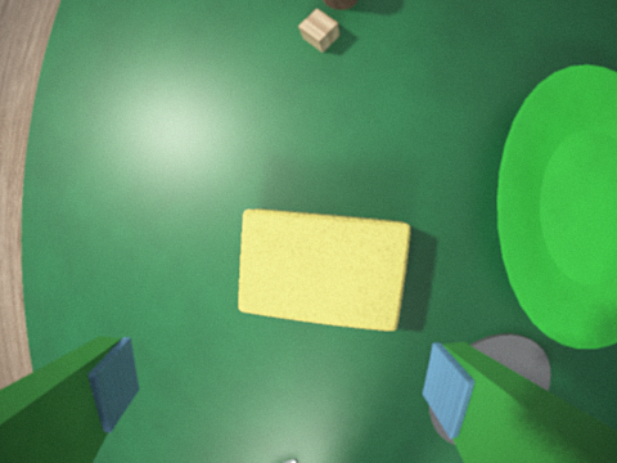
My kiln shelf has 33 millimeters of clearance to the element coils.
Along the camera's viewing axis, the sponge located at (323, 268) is 196 millimeters out.
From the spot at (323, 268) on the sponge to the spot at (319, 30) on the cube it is 151 millimeters.
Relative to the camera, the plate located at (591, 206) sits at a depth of 189 millimeters.
